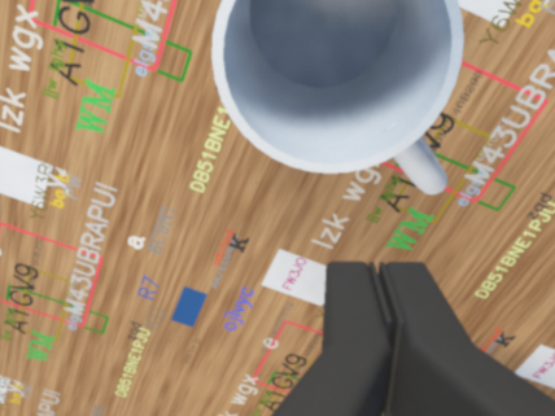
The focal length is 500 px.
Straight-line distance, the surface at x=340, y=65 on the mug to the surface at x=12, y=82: 15.2 cm.
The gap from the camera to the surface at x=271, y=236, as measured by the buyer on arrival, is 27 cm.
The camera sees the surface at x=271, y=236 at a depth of 27 cm.
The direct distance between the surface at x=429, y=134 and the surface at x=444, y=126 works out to 0.7 cm.
